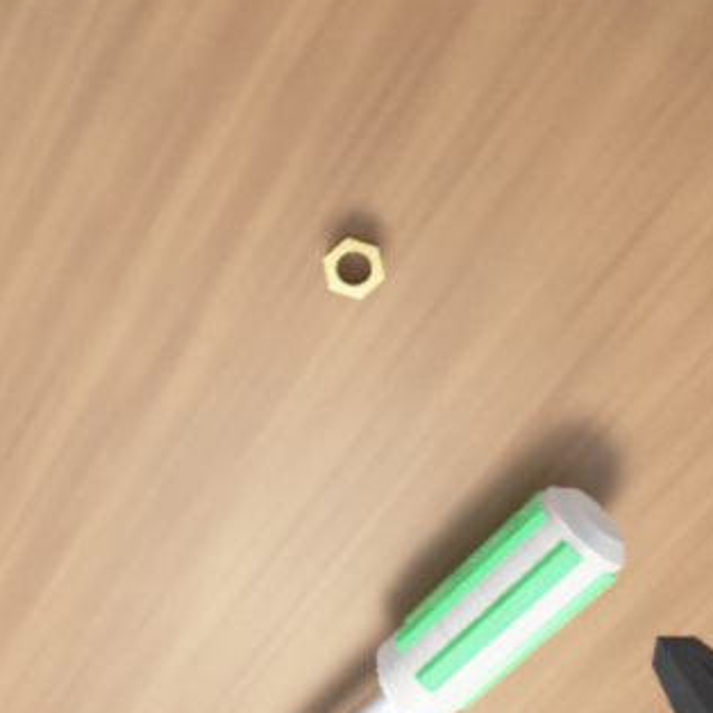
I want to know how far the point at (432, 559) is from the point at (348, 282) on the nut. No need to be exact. The distance is about 6 cm.
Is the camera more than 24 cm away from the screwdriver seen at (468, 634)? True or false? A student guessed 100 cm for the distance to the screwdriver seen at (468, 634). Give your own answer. false
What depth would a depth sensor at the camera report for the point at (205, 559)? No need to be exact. Roughly 18 cm.
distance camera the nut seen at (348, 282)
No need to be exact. That's 15 cm.
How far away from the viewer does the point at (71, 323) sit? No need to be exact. Approximately 16 cm.
